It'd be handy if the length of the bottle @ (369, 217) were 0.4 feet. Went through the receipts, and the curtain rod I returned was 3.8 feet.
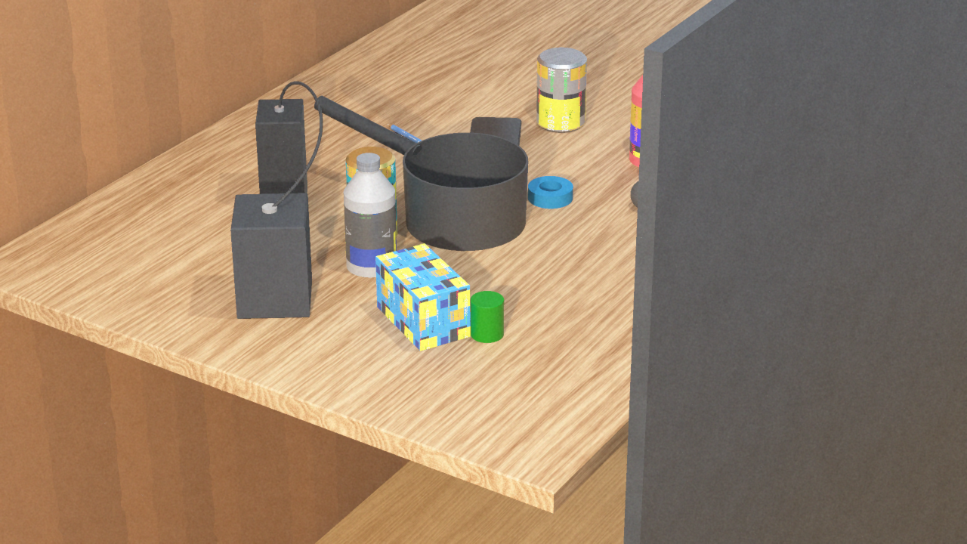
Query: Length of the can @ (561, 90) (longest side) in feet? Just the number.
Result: 0.4
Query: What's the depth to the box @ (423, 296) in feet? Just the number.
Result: 8
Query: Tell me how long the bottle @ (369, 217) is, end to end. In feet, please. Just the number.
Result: 0.5
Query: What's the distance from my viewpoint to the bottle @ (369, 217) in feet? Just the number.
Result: 8.5
